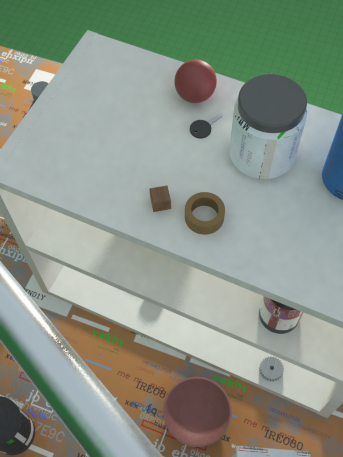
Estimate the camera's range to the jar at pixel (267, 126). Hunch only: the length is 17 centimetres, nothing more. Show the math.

True span ~ 12.4 cm
Endpoints: (252, 176), (280, 75)
Apparent span = sqrt((280 - 252)**2 + (176 - 75)**2) = 105 px
Focal length ~ 610 px
Distance from the camera = focal length * true span / apparent span = 610 * 12.4 / 105 = 72.0 cm
